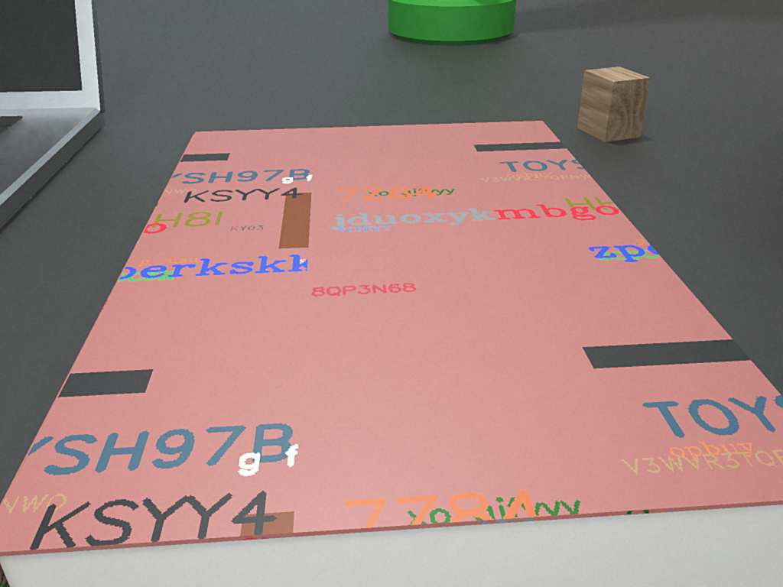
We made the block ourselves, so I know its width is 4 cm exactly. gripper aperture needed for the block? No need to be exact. 4 cm
